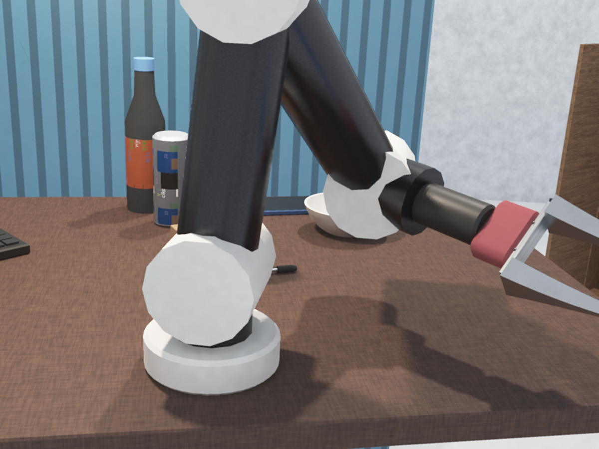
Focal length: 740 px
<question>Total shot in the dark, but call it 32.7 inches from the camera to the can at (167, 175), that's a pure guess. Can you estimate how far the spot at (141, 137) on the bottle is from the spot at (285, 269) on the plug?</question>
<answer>13 inches</answer>
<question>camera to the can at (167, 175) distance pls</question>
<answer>41.5 inches</answer>
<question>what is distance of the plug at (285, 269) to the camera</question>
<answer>36.9 inches</answer>
